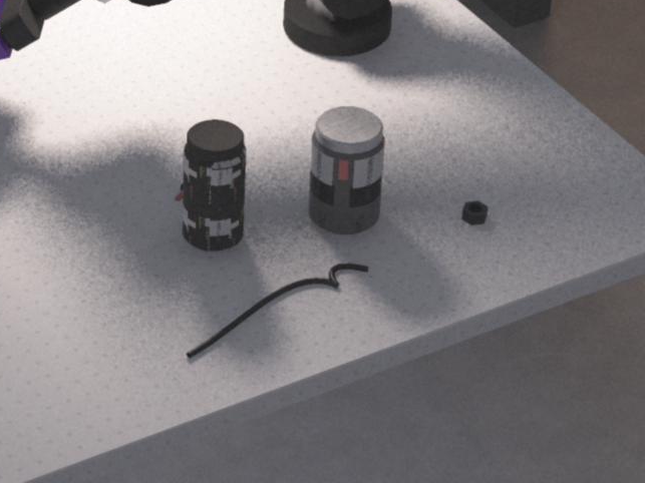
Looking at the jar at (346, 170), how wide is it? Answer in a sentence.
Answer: That'd be about 0.08 m.
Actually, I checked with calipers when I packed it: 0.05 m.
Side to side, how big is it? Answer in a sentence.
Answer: The answer is 0.05 m.
